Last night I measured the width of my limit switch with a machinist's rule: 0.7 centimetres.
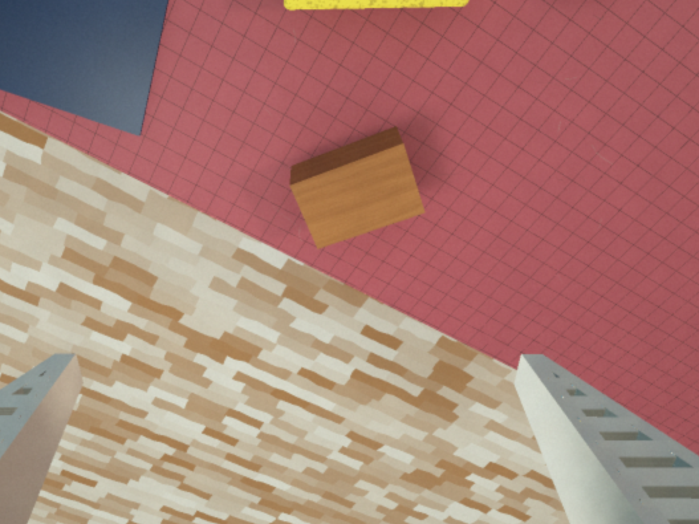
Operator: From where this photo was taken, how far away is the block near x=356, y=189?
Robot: 39.6 centimetres
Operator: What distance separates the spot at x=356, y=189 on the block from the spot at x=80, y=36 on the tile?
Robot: 21.2 centimetres
